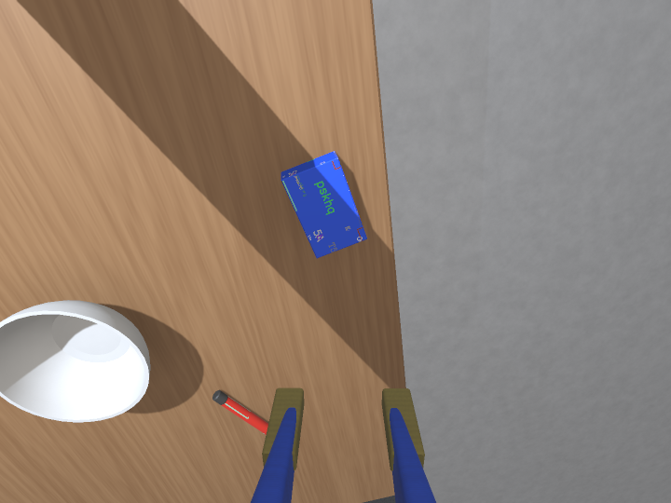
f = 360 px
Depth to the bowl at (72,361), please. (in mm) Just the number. 324
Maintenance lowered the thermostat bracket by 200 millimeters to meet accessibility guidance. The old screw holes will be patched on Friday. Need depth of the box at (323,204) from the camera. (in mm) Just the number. 270
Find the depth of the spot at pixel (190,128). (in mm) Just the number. 254
